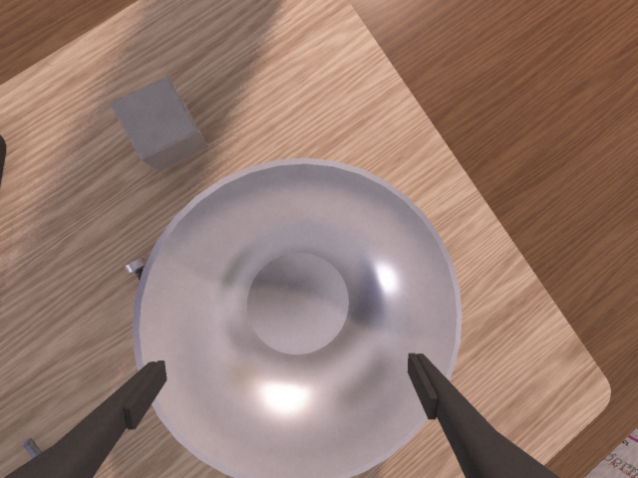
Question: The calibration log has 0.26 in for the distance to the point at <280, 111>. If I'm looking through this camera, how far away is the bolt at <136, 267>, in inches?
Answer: about 8.2 in

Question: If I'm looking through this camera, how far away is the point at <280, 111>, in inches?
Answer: Roughly 9.1 in. The 0.26 in figure must have the wrong number or unit.

